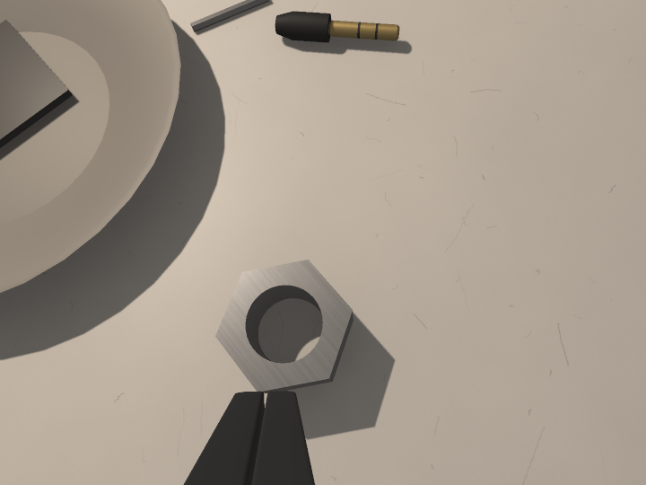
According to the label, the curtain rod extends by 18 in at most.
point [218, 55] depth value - 8 in
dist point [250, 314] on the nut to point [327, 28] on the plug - 5 in
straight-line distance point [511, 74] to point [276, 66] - 4 in
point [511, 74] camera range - 8 in
